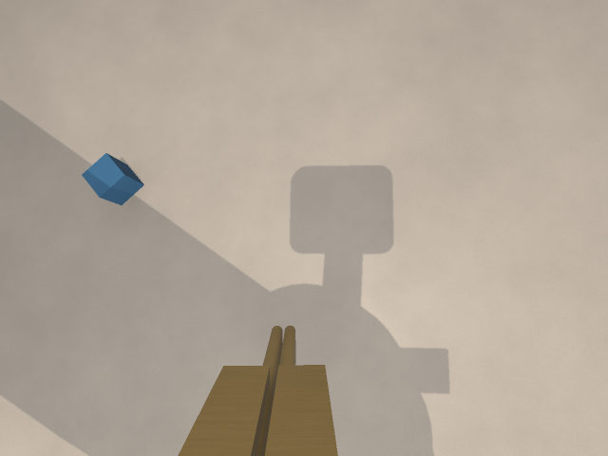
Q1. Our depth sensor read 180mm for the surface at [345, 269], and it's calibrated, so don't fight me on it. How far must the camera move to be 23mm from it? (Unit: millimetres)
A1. 157

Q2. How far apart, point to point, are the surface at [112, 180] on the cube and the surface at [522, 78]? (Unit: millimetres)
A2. 245

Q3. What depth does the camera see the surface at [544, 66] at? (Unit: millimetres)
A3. 188

